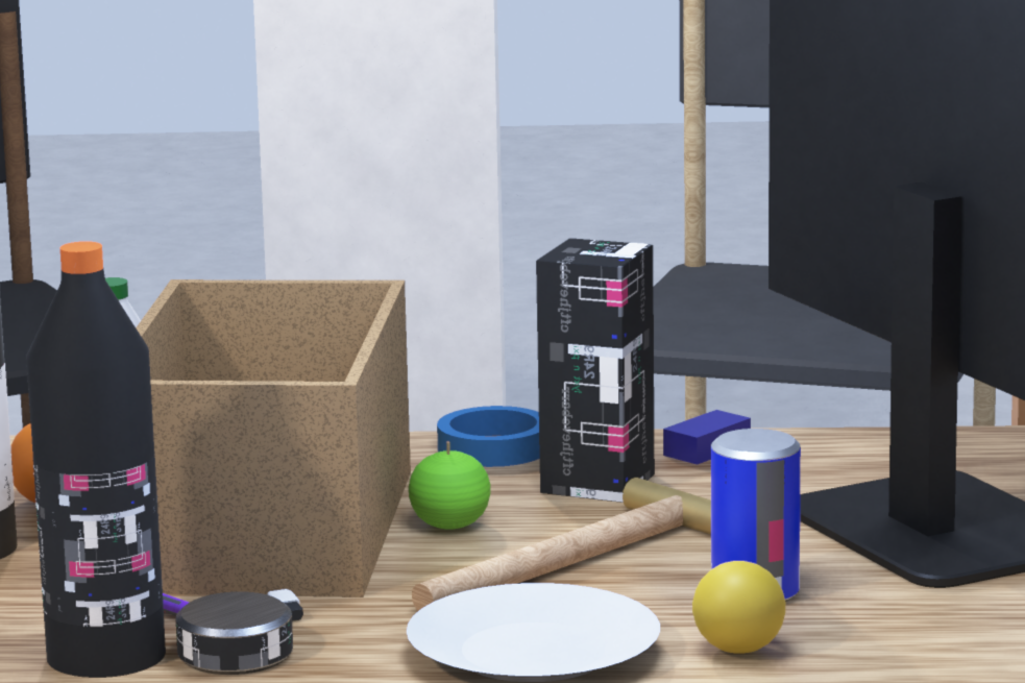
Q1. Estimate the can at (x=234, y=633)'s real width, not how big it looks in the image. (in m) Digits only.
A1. 0.08

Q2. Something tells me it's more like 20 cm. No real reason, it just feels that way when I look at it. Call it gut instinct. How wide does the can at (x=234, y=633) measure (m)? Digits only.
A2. 0.08

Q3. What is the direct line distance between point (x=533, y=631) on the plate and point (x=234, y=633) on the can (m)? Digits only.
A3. 0.23

